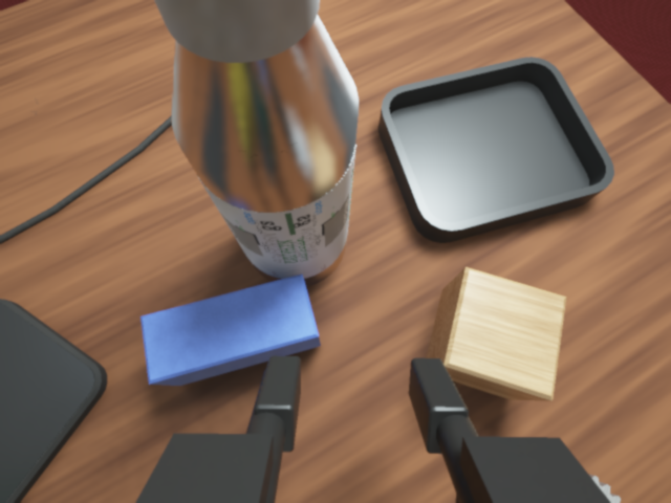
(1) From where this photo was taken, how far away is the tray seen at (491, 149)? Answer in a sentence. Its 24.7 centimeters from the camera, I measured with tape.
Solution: The tray seen at (491, 149) sits 24.7 centimeters from the camera.
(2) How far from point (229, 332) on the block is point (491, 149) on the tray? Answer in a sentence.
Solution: The straight-line distance between point (491, 149) on the tray and point (229, 332) on the block is 18.4 centimeters.
